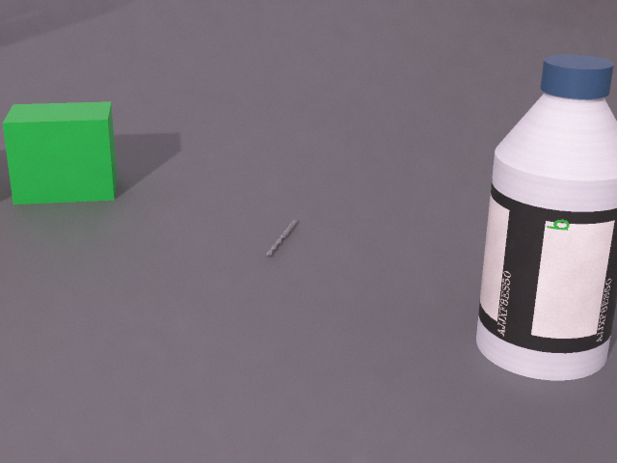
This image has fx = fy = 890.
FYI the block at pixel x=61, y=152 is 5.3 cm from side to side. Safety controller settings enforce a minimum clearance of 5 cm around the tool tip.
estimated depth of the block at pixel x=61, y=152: 45.3 cm
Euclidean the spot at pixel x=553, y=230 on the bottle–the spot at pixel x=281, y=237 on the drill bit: 15.7 cm
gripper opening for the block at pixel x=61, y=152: 5.3 cm
